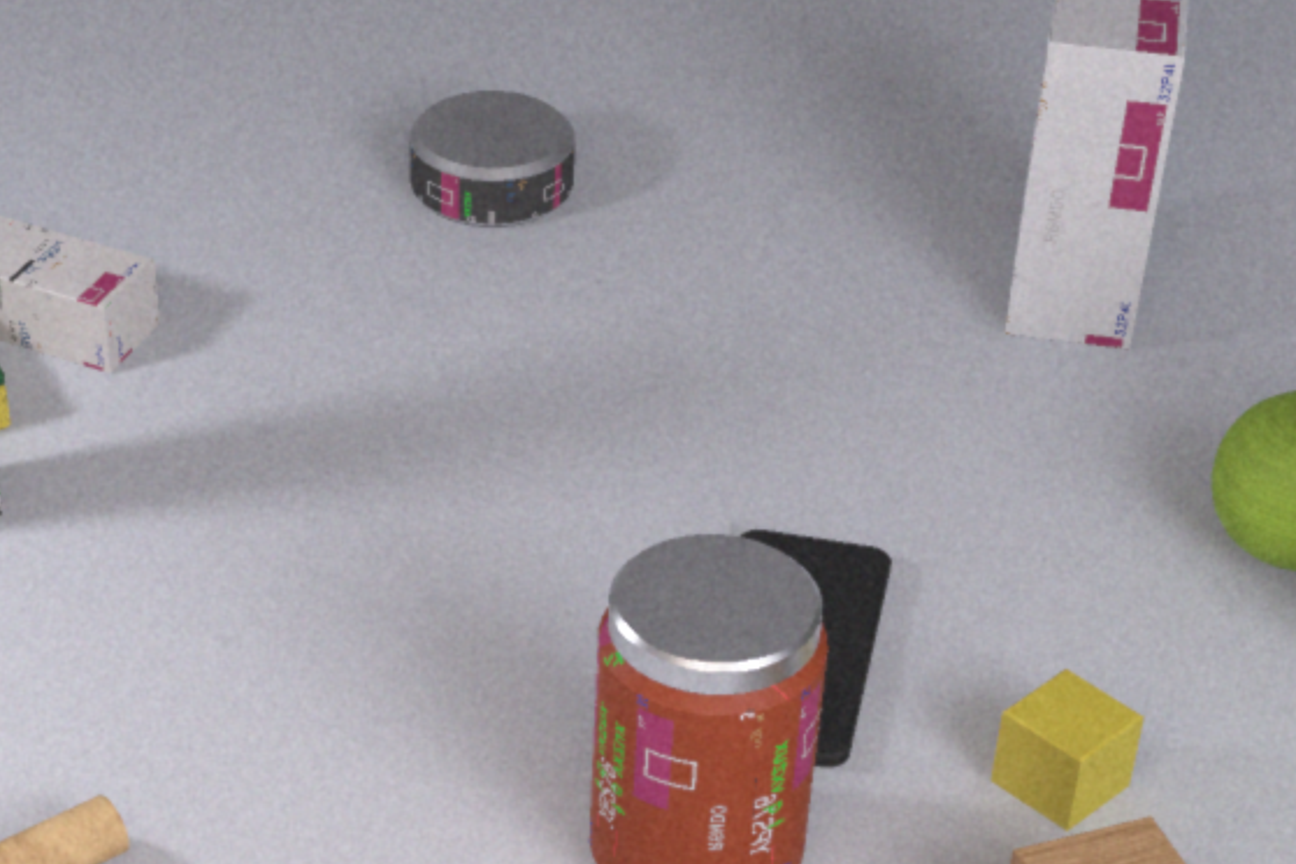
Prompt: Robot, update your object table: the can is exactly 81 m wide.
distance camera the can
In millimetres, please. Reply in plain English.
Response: I'd say 1462 mm.

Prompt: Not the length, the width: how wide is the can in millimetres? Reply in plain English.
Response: Roughly 81 mm. The 81 m figure must have the wrong number or unit.

